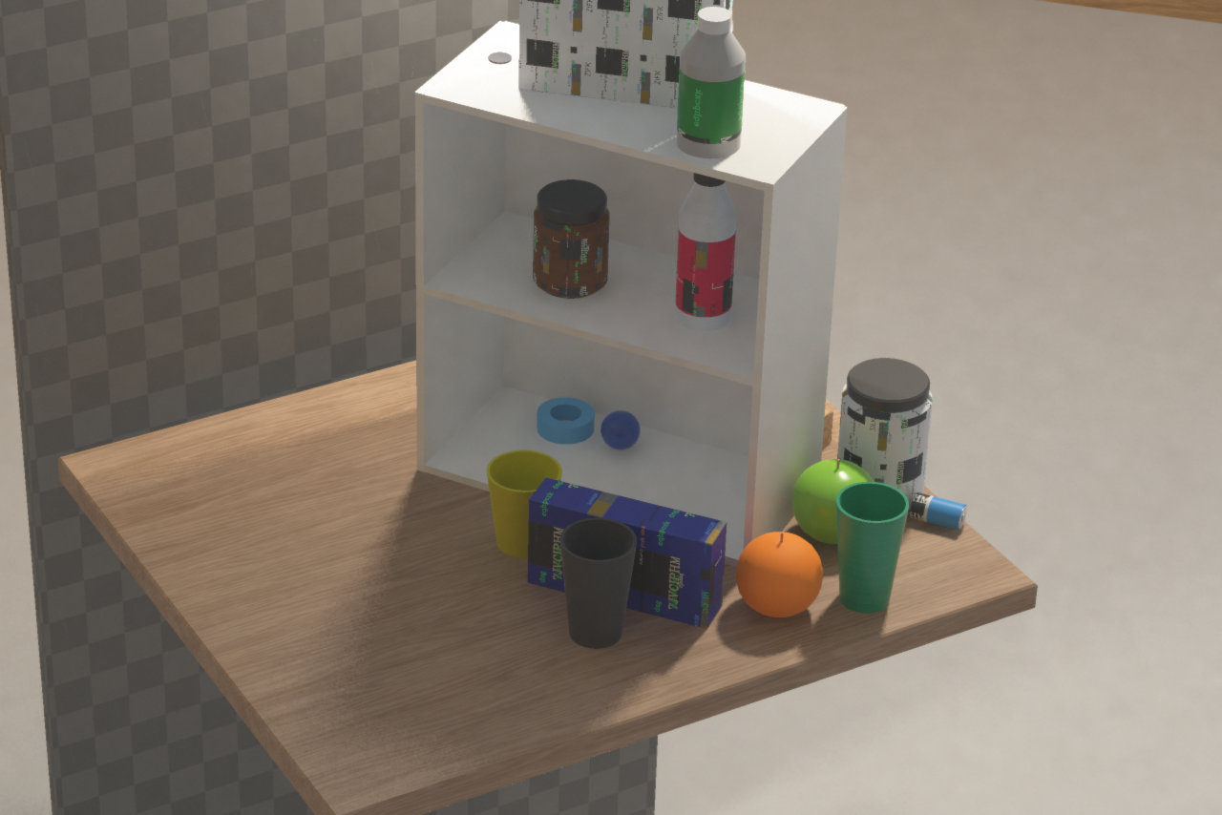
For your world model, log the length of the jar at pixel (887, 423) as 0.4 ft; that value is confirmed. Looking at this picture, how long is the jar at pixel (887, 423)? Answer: 0.4 ft
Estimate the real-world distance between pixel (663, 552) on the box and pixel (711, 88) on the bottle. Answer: approximately 1.4 ft
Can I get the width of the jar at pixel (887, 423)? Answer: approximately 0.3 ft
